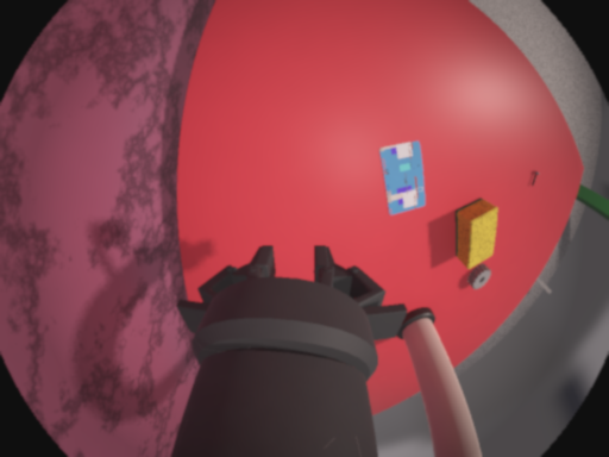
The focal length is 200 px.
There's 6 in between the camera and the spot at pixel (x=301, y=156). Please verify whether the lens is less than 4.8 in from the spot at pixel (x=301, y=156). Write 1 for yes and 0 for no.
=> 0
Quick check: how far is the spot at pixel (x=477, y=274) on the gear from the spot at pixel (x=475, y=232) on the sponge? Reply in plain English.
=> It comes to 3.9 in.
